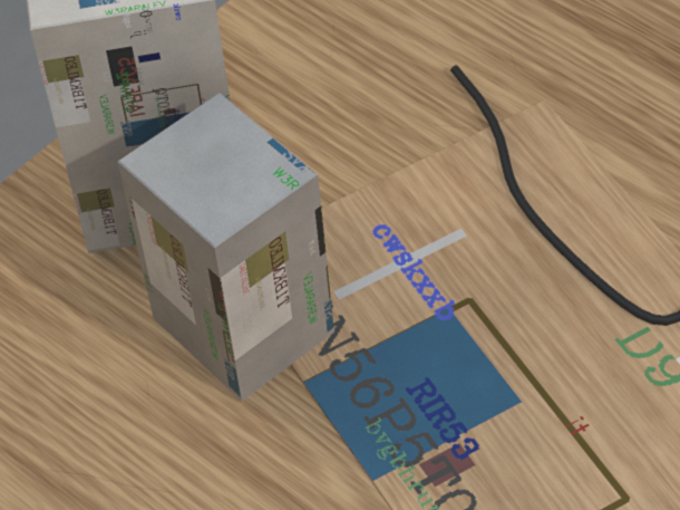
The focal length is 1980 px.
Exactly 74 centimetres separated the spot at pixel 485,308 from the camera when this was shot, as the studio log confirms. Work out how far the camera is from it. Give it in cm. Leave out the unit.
74
